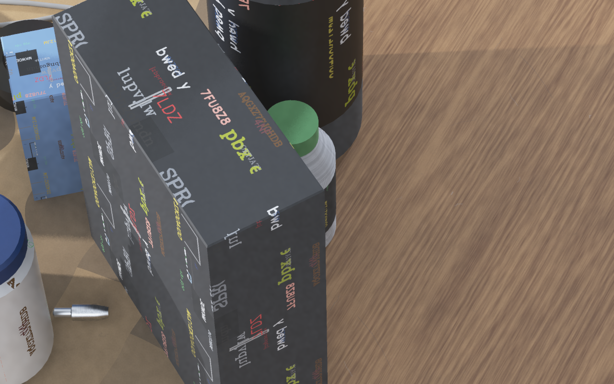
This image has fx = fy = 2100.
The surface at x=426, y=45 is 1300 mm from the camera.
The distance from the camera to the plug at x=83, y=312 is 1182 mm.
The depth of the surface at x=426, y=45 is 1300 mm.
